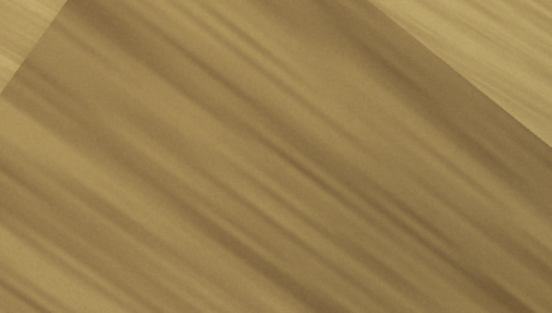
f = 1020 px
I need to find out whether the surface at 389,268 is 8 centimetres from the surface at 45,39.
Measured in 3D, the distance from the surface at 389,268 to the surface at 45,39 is 7.2 centimetres.
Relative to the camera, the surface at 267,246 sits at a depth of 18.1 centimetres.
